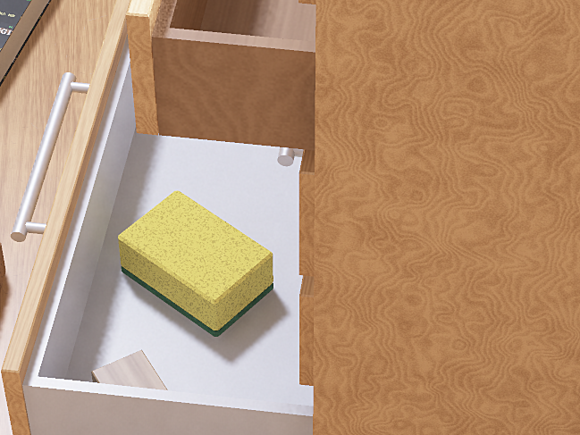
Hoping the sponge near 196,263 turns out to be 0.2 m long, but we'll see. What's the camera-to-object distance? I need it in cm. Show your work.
Actual size ≈ 10.4 cm
Endpoints: (137, 220), (255, 303)
Apparent size = √((255 - 137)² + (303 - 220)²) = 144 px
Focal length ≈ 1880 px
Distance = focal length · actual size / apparent size = 1880 · 10.4 / 144 = 135.8 cm
